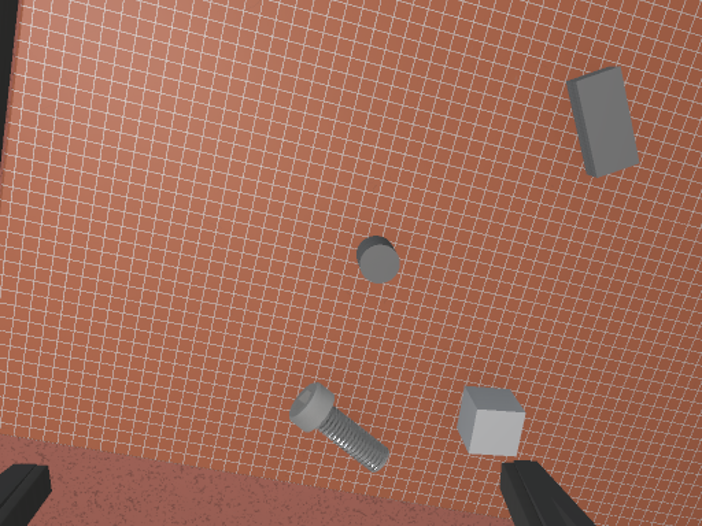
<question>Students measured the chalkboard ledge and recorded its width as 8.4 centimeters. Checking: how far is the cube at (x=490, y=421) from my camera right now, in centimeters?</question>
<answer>About 41.5 centimeters.</answer>
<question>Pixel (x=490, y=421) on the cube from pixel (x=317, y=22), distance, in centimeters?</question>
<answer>About 27.1 centimeters apart.</answer>
